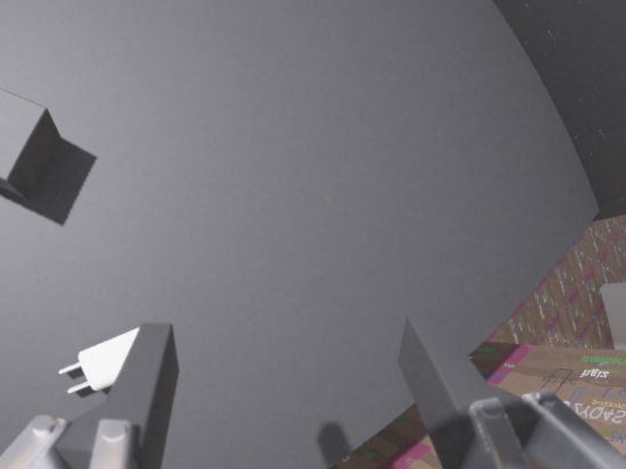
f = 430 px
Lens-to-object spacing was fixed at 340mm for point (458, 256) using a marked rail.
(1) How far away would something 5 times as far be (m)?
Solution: 1.7 metres
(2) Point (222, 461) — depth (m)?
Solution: about 0.247 metres
